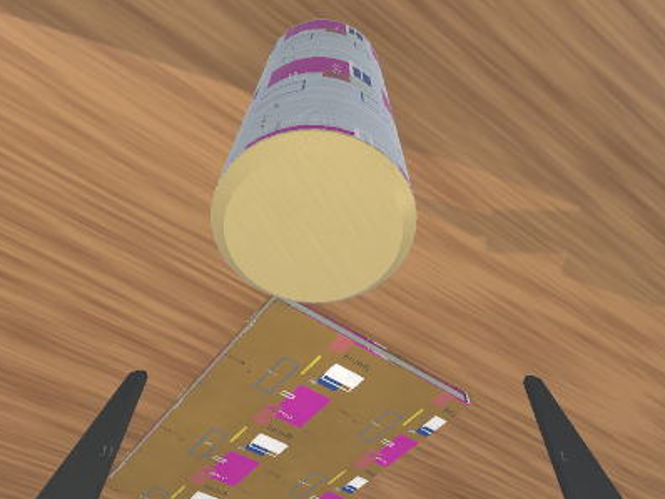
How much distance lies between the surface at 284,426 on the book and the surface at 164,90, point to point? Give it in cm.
24.4 centimetres
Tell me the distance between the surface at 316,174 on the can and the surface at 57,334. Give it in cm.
28.5 centimetres
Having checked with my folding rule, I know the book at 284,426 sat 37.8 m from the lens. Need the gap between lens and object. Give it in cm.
I think there's been a mix-up: it looks like 37.8 centimetres, not 37.8 m.
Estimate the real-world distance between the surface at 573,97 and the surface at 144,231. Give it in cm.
23.7 centimetres
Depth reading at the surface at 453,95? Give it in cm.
24.5 centimetres
